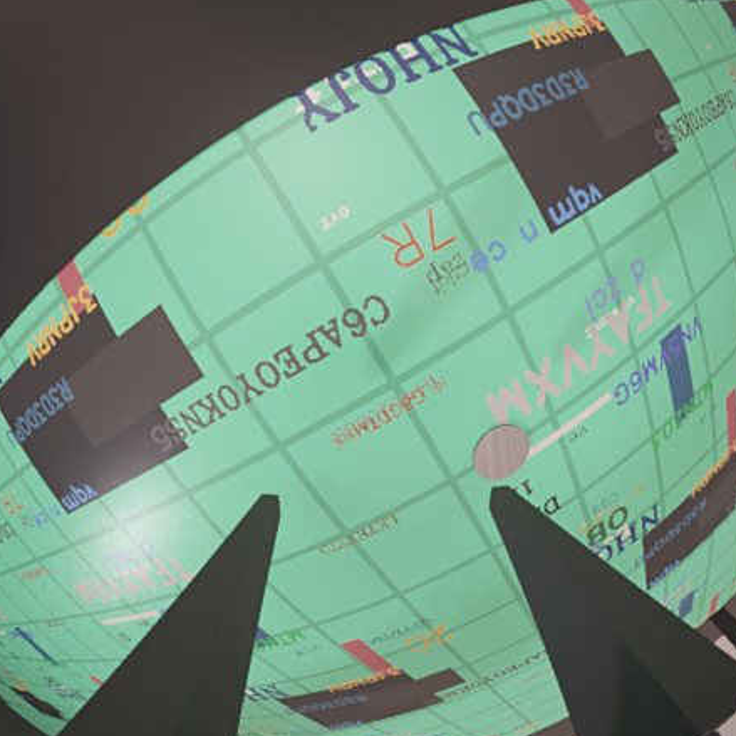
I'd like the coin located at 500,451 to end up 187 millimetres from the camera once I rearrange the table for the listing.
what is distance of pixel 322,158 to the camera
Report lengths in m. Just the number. 0.111
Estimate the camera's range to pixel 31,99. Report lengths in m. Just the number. 0.681
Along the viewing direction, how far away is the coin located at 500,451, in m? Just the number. 0.14
